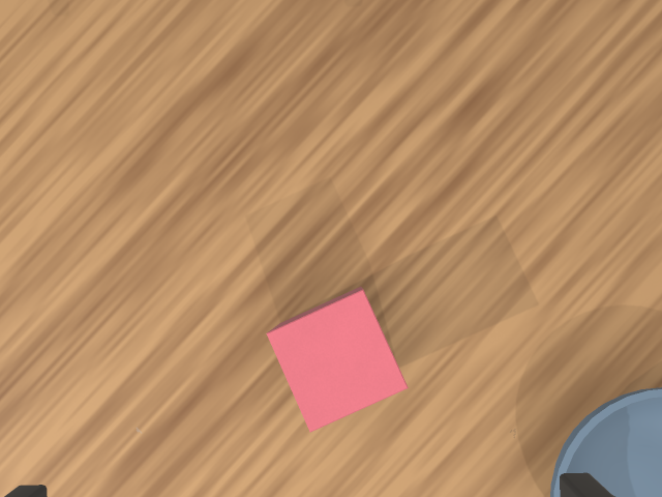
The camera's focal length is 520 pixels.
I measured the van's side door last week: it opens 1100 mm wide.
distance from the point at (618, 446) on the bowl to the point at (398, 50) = 203 mm
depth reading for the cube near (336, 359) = 195 mm
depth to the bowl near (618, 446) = 226 mm
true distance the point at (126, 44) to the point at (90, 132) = 45 mm
